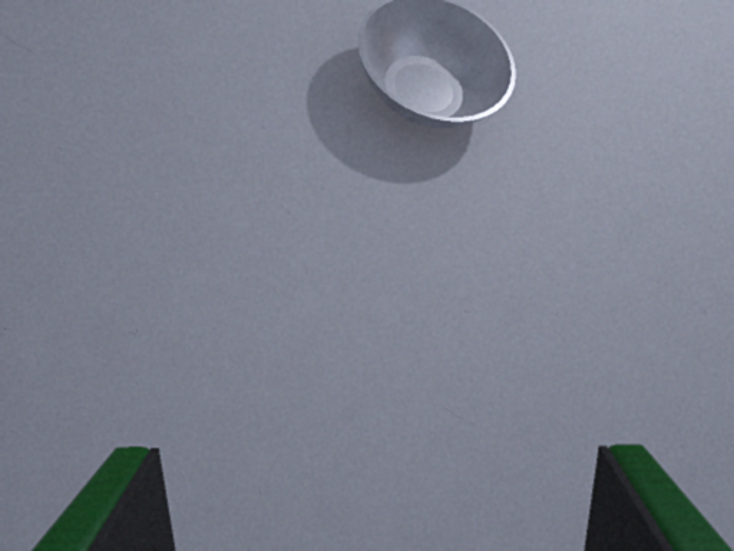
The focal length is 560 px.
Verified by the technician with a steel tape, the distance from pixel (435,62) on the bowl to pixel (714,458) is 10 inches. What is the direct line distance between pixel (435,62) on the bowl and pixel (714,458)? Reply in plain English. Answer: A string stretched from pixel (435,62) on the bowl to pixel (714,458) would measure 10 inches.
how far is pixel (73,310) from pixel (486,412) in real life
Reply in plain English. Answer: Going straight from pixel (486,412) to pixel (73,310) covers 7 inches.
